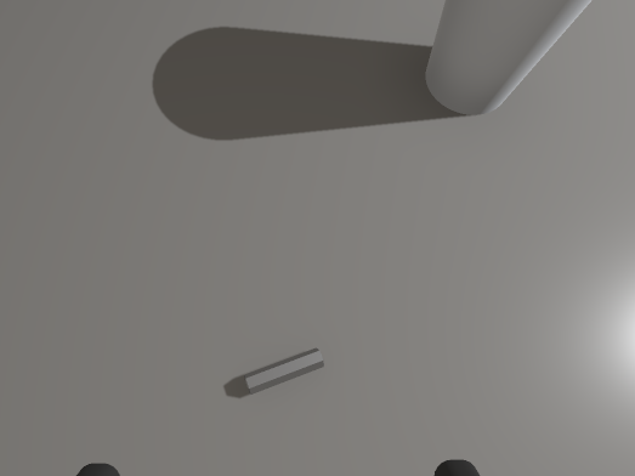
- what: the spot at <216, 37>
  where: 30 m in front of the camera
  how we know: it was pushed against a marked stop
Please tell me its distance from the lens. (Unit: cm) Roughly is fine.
That 30 m doesn't fit this picture. I'd estimate 30 centimetres.
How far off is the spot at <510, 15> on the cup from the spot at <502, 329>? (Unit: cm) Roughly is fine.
14 centimetres
